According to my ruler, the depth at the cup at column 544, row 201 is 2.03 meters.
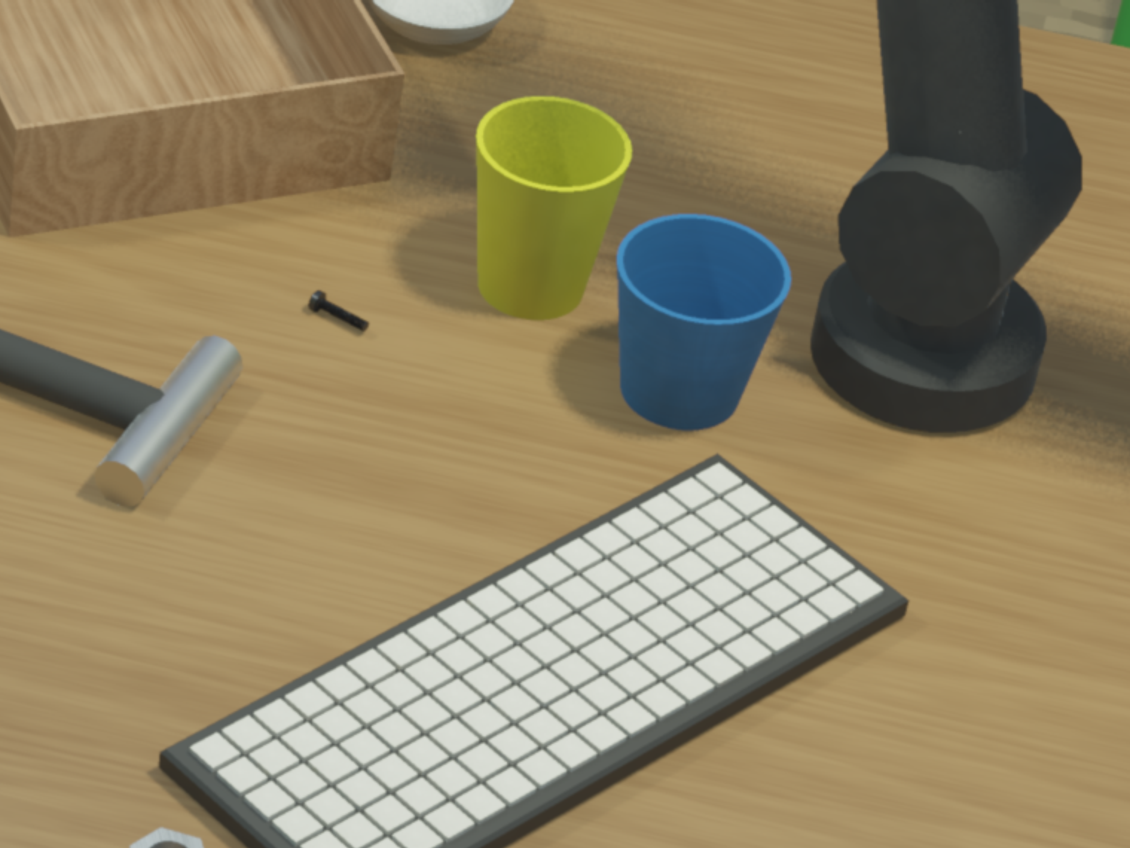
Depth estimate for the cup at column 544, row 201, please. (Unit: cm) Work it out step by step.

Distance from the camera: about 203.0 cm (from the question)
So the depth is 203.0 cm.
